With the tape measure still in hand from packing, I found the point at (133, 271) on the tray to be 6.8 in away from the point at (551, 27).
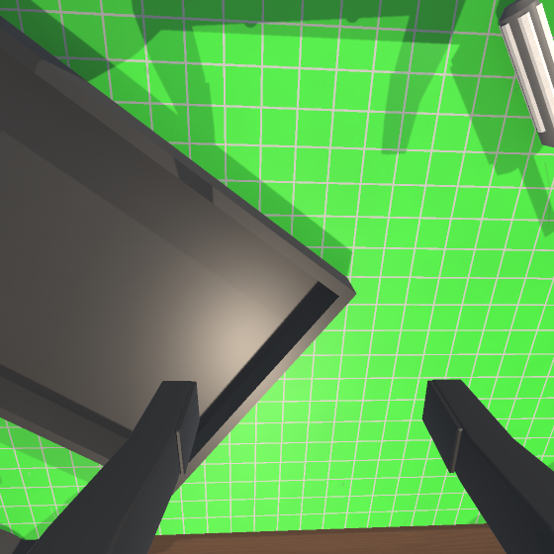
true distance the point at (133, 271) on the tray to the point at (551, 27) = 6.8 in.
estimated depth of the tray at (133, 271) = 6.2 in.
